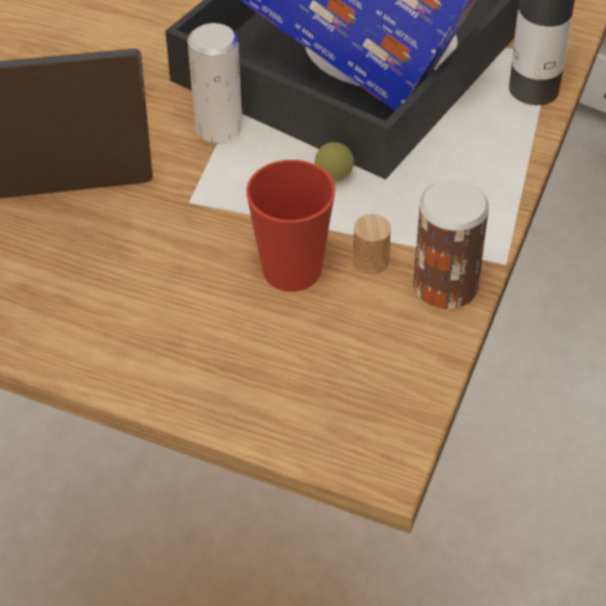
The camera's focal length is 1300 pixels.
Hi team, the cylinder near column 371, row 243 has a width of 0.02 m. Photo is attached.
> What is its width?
0.02 m
